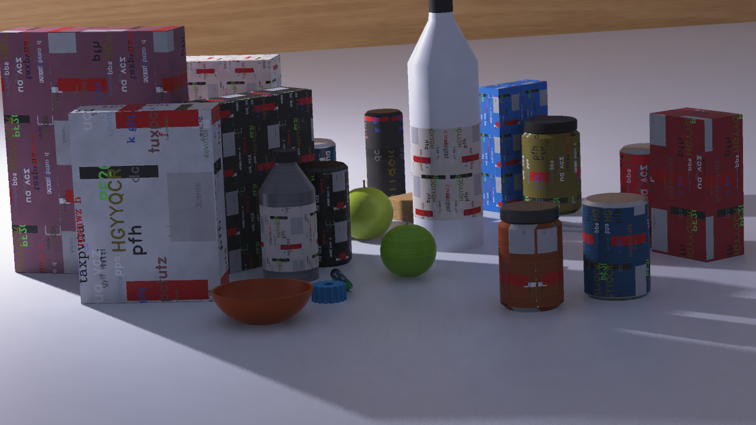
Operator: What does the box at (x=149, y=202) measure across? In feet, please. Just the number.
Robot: 0.6
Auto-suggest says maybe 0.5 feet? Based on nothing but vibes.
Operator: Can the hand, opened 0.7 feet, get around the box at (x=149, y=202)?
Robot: Yes.
